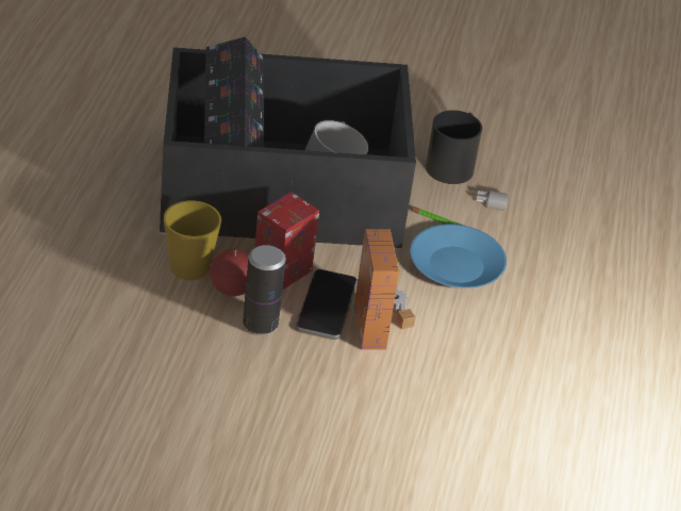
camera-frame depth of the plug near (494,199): 2.72 meters
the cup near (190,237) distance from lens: 2.46 meters
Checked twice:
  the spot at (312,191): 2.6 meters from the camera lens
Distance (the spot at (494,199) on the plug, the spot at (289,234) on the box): 0.42 meters
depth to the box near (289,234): 2.5 meters
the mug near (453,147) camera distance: 2.77 meters
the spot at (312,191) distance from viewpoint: 2.6 meters
